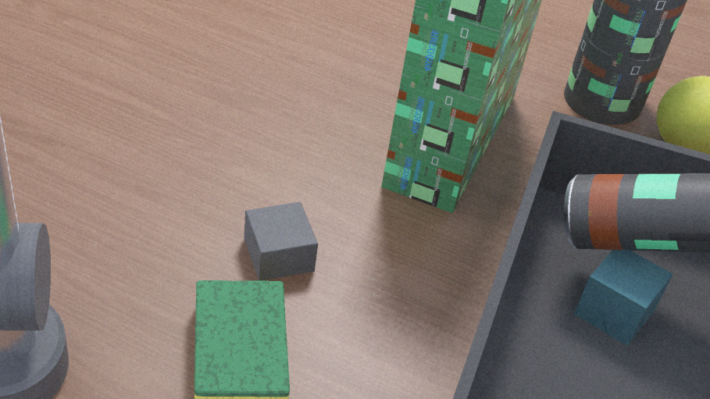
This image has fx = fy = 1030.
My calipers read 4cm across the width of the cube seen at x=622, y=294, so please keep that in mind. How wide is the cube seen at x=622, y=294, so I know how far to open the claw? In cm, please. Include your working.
Physical size ≈ 4.0 cm (your figure)
No estimate is needed, so the answer is 4.0 cm.
